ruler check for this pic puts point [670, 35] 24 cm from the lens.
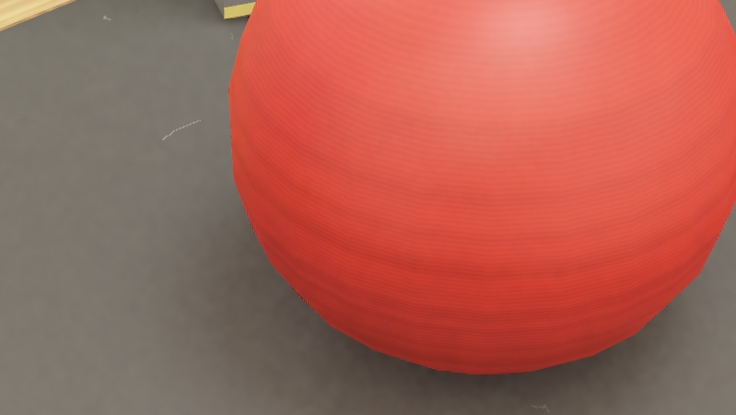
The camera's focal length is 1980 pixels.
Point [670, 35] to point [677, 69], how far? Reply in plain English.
0.4 cm
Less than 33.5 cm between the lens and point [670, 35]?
yes
